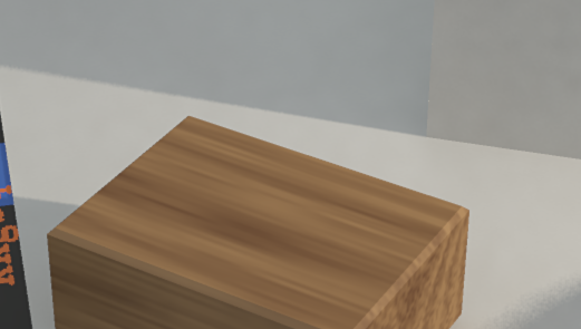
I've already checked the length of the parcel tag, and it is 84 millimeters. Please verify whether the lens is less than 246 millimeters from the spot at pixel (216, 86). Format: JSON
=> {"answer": false}
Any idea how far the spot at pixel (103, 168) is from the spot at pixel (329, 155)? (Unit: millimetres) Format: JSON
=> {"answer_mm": 47}
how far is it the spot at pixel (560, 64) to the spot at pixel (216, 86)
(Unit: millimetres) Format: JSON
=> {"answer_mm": 79}
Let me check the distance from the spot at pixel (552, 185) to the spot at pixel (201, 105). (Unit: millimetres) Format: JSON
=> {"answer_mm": 79}
